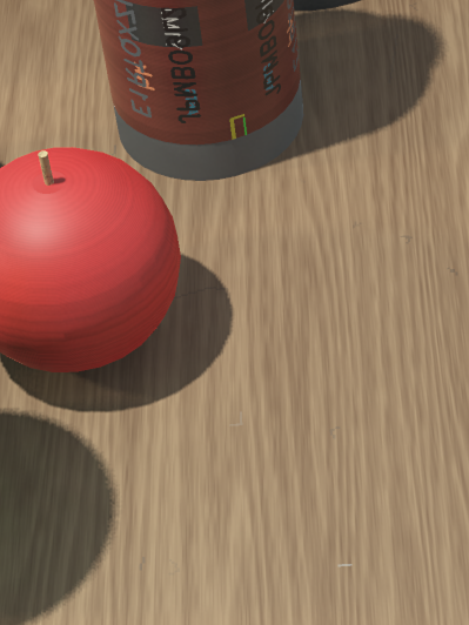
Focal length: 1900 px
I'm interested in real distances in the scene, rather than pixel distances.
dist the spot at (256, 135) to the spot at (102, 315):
10 cm.
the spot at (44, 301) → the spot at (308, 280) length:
9 cm.
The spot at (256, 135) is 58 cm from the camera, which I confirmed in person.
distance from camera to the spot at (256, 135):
58 cm.
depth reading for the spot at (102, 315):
50 cm.
